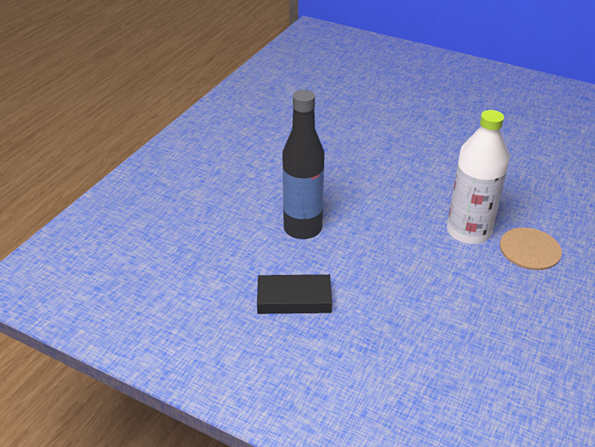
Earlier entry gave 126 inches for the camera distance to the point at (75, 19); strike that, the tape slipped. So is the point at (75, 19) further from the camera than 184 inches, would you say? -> No.
